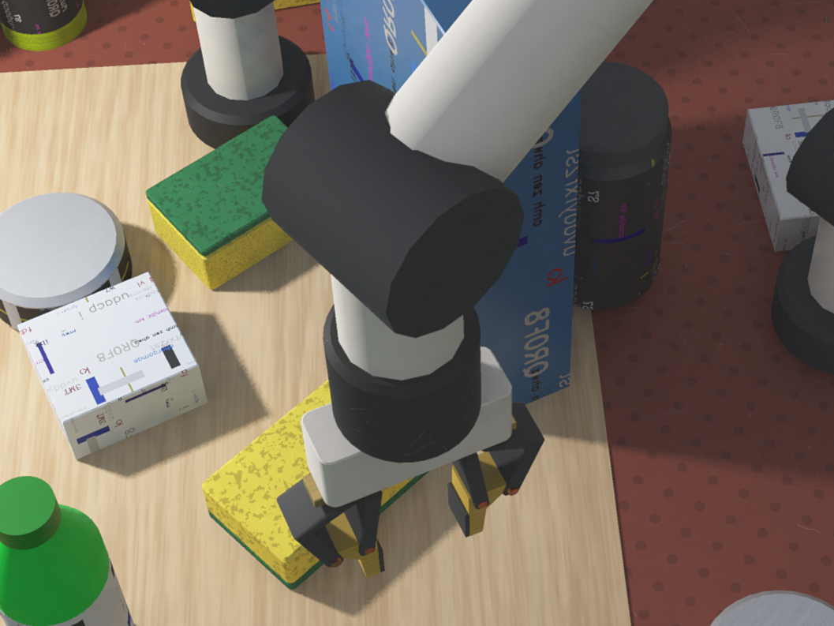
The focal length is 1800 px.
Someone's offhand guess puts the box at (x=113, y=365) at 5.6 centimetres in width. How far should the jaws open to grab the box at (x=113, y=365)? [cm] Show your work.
Depth ≈ 97.3 cm
Edges: (45, 393), (182, 334)
Apparent span = √((182 − 45)² + (393 − 334)²) = 149 px
Actual span = depth × apparent span ÷ focal length = 97.3 × 149 ÷ 1800 = 8.1 cm
